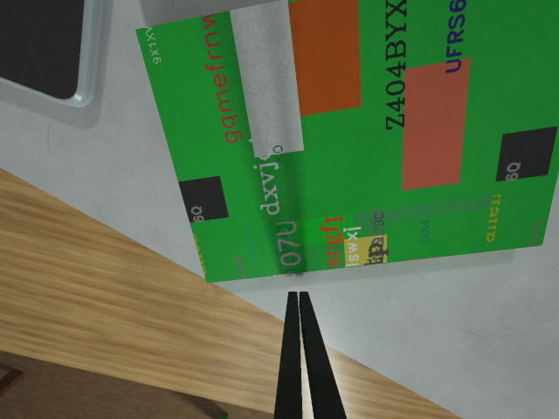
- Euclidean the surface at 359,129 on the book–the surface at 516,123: 0.065 metres
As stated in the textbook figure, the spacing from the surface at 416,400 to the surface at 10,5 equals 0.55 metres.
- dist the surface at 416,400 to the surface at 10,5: 0.55 metres
